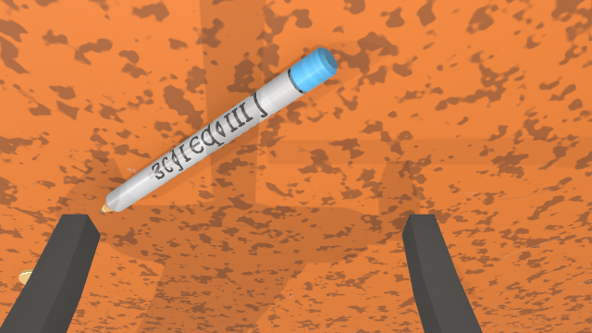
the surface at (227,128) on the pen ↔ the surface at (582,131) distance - 10.8 cm
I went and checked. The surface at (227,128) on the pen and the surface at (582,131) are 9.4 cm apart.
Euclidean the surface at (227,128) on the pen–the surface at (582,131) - 9.4 cm
